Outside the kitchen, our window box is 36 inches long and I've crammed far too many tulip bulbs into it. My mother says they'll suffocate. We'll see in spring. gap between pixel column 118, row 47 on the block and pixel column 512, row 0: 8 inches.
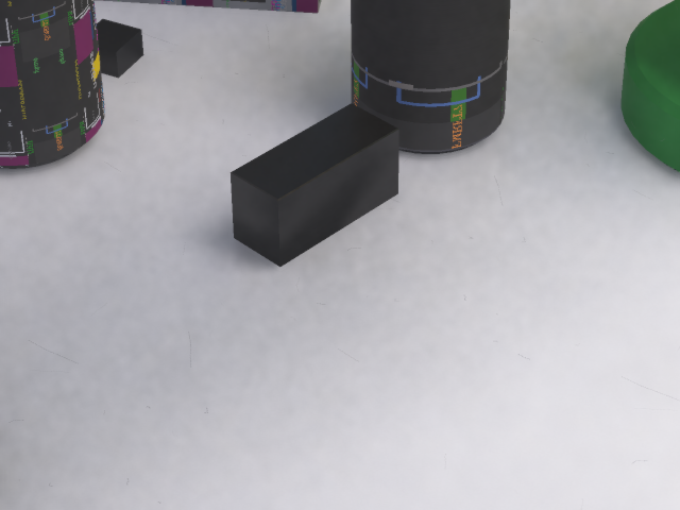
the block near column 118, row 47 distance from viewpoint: 37 inches
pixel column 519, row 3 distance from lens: 39 inches
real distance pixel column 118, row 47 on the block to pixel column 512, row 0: 8 inches
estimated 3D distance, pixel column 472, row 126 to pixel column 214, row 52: 6 inches
